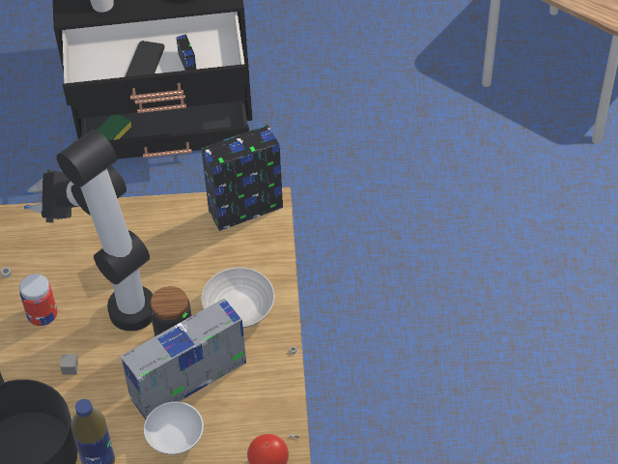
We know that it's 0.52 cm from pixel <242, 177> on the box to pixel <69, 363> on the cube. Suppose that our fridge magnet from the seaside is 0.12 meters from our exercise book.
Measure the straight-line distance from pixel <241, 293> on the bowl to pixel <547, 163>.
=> about 1.46 meters
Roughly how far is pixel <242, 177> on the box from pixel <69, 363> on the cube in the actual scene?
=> It looks closer to 0.52 meters, so I'd double-check that 0.52 cm.
